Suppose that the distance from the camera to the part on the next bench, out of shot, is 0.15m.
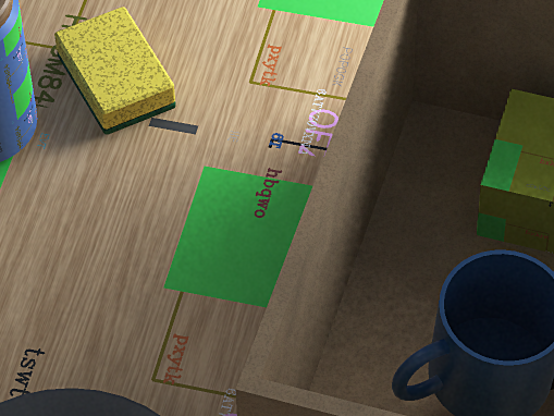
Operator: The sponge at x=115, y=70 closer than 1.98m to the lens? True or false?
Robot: True.
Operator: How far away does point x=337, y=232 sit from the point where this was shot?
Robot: Roughly 1.49m.
